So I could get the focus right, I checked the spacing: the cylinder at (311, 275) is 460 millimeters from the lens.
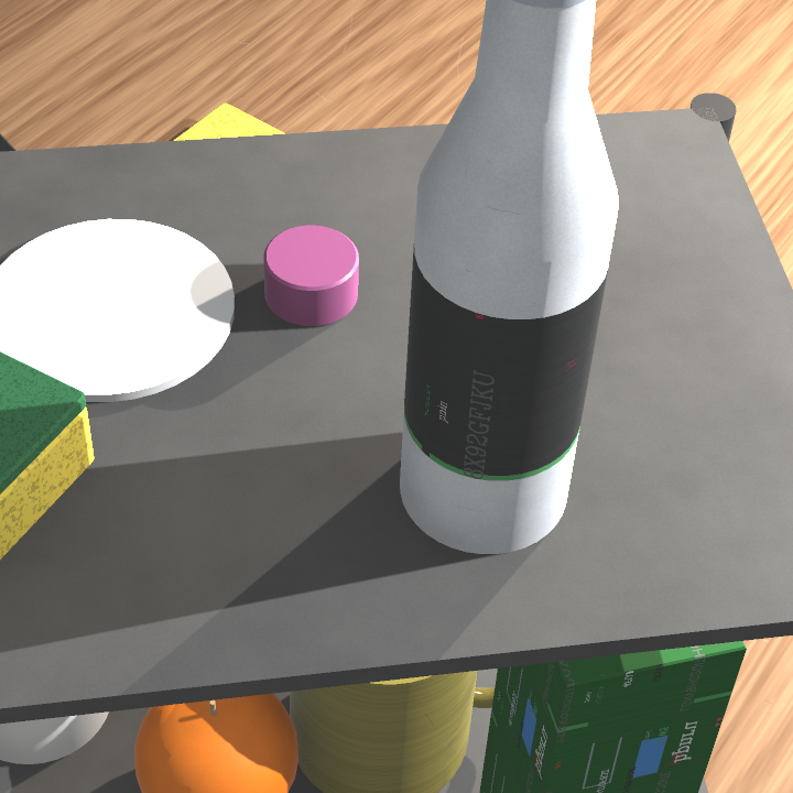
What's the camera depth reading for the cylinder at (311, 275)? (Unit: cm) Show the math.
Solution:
Distance from the camera ≈ 46.0 cm (from the question)
There's nothing to calculate: the depth is 46.0 cm.
